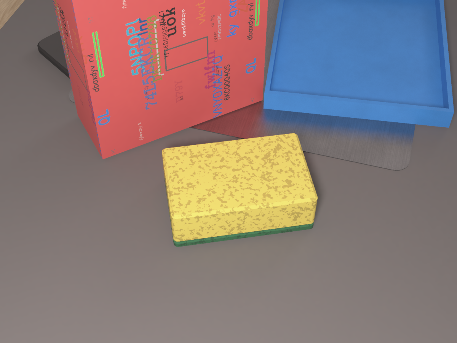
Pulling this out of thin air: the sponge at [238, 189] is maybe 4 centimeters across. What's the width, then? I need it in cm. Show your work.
Distance: about 55.6 cm
Opposite edges: (234, 140), (247, 237)
Span in the image = sqrt((247 - 234)^2 + (237 - 140)^2) = 98 px
Focal length: about 710 px
Actual span = distance * span in the image / focal length = 55.6 * 98 / 710 = 7.7 cm
